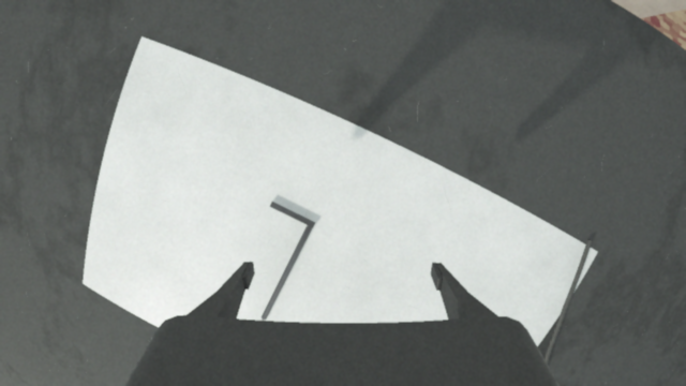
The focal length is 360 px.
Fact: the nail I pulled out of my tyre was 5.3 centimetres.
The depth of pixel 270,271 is 23.4 centimetres.
